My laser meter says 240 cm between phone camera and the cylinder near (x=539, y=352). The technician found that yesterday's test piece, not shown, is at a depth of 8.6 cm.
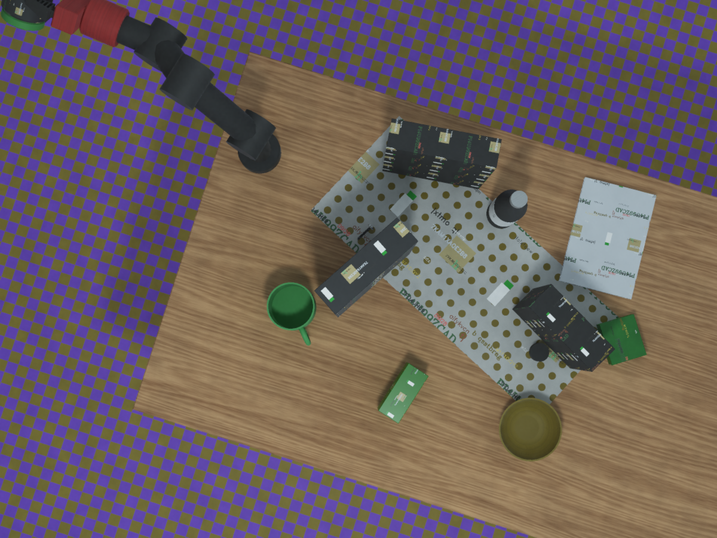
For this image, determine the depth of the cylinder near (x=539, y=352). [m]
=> 2.4 m
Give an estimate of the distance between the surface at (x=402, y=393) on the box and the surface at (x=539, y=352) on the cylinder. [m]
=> ~0.34 m
